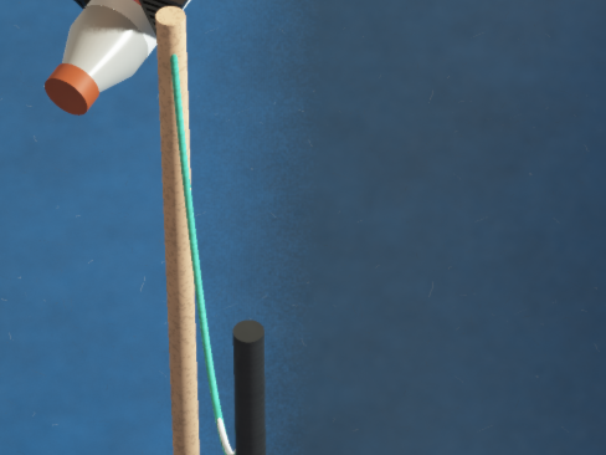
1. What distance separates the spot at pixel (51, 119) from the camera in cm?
219 centimetres
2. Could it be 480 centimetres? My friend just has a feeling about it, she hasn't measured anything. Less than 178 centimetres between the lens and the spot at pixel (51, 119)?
No
